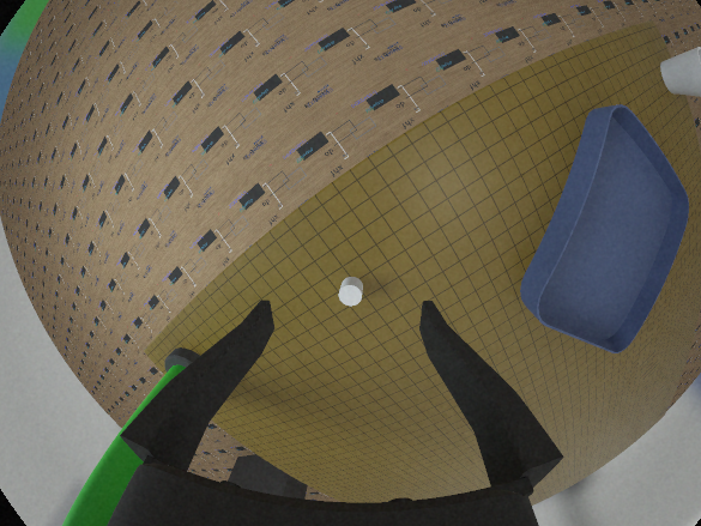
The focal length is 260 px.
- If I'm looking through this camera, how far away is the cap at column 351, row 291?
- approximately 21.8 cm
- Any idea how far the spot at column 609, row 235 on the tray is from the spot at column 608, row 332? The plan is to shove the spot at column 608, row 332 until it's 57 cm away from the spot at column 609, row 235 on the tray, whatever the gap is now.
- approximately 14.5 cm
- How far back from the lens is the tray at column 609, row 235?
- approximately 18.6 cm
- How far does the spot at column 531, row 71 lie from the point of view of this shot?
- approximately 15.1 cm
